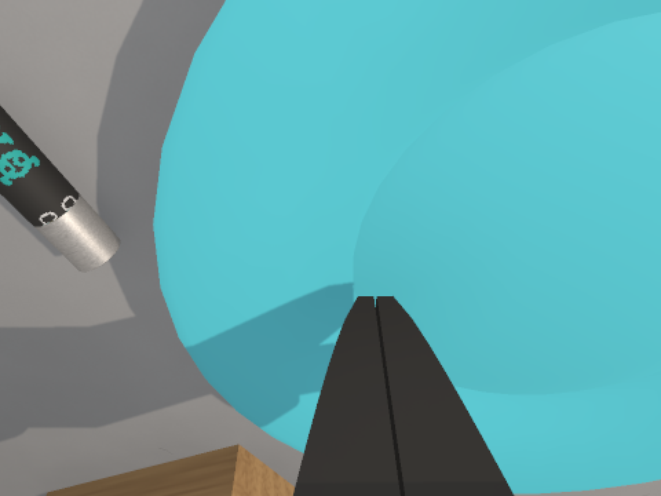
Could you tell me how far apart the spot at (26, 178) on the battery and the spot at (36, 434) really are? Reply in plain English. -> 167 mm or so.
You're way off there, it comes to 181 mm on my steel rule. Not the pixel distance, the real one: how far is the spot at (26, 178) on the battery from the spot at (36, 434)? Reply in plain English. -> Based on your figure, 181 mm.
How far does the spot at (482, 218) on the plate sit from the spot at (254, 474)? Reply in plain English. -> Straight line: 189 mm.
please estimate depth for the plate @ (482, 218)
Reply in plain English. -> The camera is 143 mm from the plate @ (482, 218).
